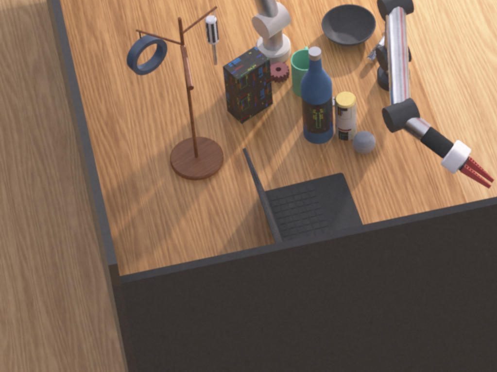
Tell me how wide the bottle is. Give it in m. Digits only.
0.07
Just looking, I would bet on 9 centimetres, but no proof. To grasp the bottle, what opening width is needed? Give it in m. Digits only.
0.07
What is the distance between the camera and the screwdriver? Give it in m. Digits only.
4.51
